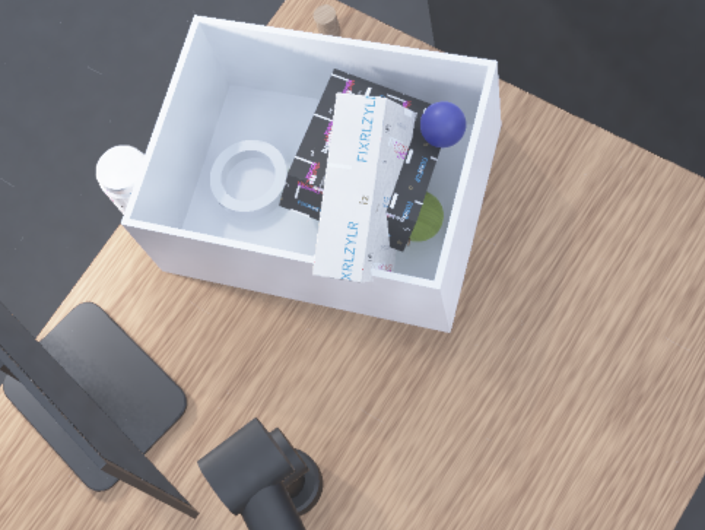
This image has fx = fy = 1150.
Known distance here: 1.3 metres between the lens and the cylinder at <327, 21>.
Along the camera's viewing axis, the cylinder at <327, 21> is 1.3 metres out.
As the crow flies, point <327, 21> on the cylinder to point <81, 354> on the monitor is 0.46 metres.
